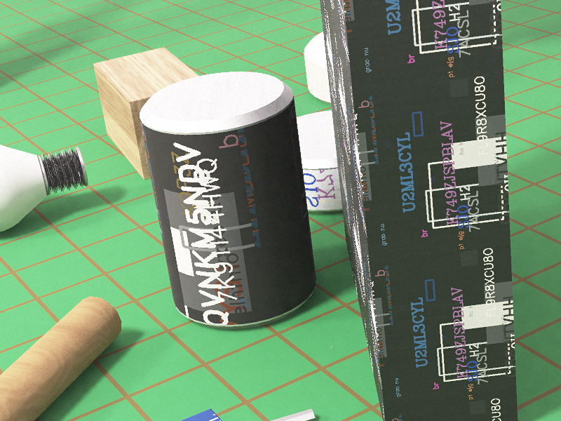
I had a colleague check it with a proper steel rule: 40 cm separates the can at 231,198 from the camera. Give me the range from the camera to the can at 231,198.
40 cm
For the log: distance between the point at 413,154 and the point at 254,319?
12.9 cm
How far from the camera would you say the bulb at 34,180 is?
51.7 cm
